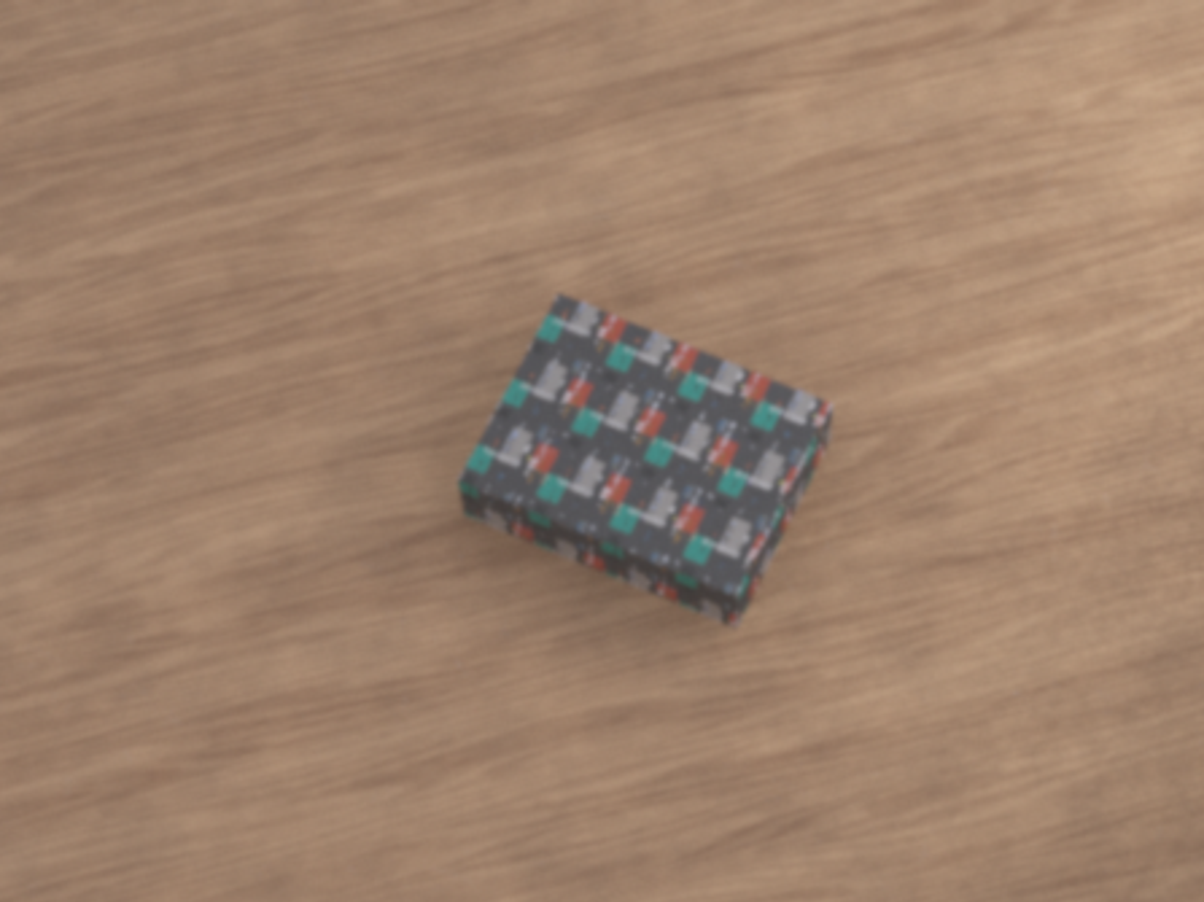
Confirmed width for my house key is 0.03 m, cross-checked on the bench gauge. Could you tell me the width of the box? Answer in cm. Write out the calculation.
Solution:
Distance from the camera ≈ 235.1 cm
Edges: (501, 397), (789, 518)
Apparent size = √((789 − 501)² + (518 − 397)²) = 312 px
Focal length ≈ 3390 px
Real size = distance from the camera × apparent size / focal length = 235.1 × 312 / 3390 = 21.6 cm
